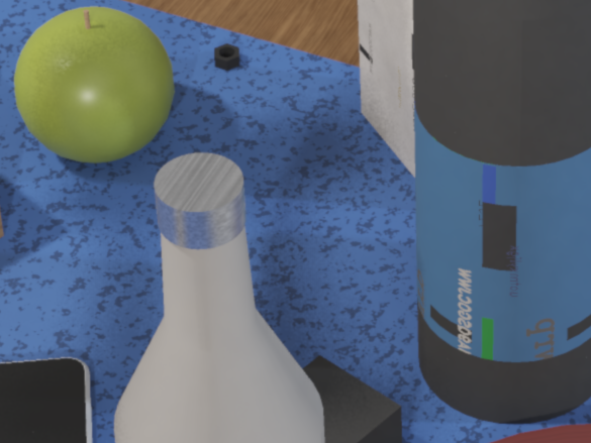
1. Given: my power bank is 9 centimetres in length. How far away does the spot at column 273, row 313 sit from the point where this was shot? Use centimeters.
Around 134 centimetres
